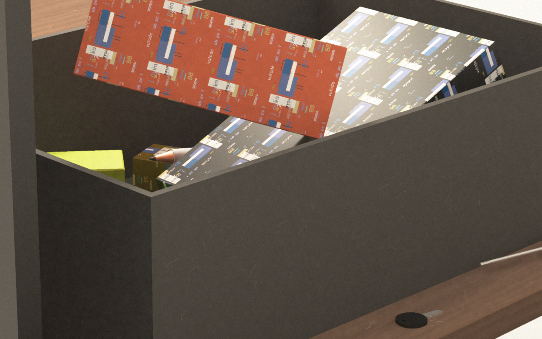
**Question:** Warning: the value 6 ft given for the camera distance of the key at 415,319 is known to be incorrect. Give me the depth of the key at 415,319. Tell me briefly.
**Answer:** The distance from the camera to the key at 415,319 is 5 ft.

